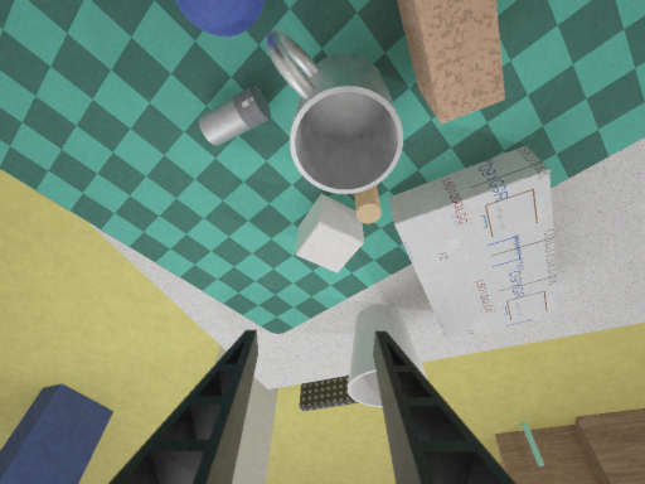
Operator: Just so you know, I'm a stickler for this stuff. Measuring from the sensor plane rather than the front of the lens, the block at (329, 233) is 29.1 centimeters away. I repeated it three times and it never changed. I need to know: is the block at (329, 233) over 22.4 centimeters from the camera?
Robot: yes
